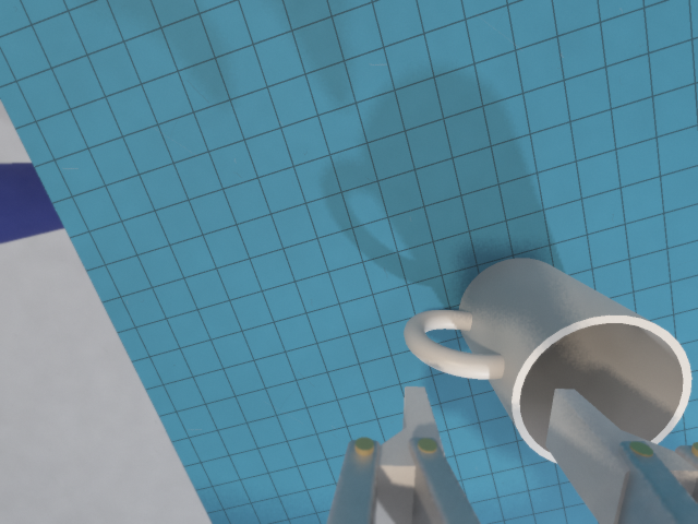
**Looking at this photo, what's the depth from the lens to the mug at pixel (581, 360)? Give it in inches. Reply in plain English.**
The camera sees the mug at pixel (581, 360) at a depth of 7.8 in.

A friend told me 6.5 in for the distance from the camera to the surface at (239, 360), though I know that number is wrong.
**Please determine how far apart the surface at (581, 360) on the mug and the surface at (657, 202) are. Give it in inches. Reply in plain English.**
Measured point to point, the surface at (581, 360) on the mug and the surface at (657, 202) are 3.6 in apart.

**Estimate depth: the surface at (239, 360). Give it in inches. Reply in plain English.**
The distance between the lens and the surface at (239, 360) is 9.1 in.

